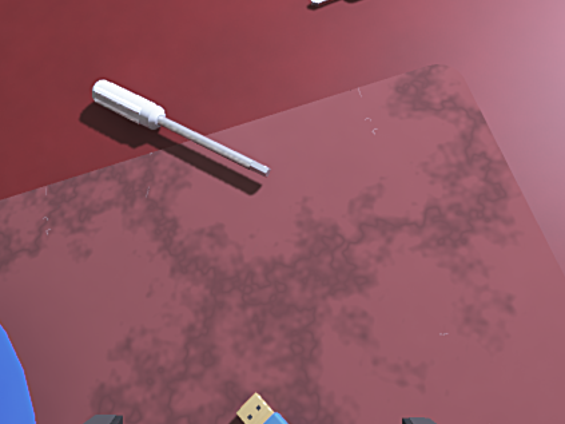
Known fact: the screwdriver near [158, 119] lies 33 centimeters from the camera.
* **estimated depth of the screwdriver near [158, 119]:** 33 centimeters
